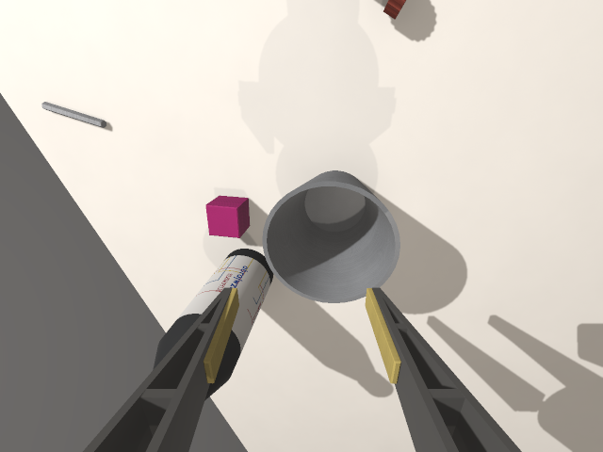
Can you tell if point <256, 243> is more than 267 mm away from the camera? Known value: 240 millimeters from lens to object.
no
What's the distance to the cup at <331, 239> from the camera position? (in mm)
211
